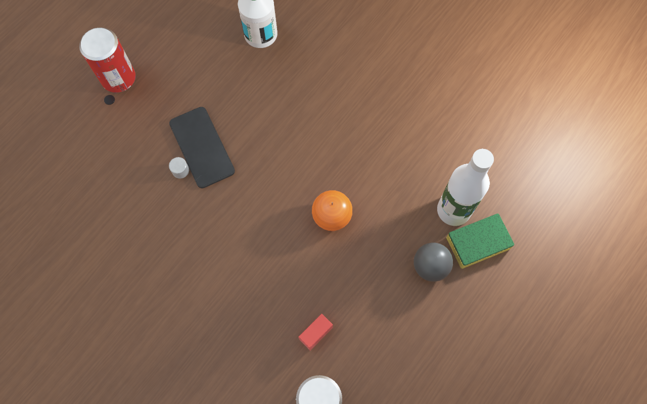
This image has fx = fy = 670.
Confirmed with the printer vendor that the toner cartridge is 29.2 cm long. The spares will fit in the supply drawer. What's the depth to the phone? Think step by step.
Physical size ≈ 7.1 cm
Opposite edges: (183, 155), (219, 138)
Apparent size = sqrt((219 - 183)^2 + (155 - 138)^2) = 40 px
Depth = focal length * physical size / apparent size = 670 * 7.1 / 40 = 118.9 cm
